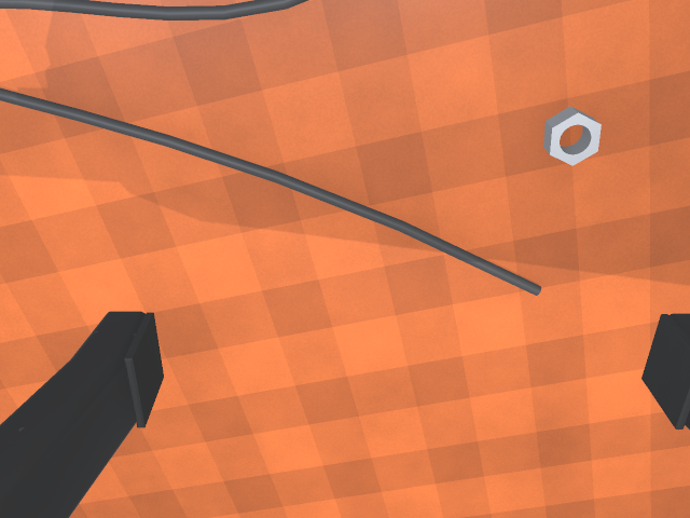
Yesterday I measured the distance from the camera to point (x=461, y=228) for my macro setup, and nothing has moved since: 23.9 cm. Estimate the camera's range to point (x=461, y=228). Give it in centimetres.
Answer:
23.9
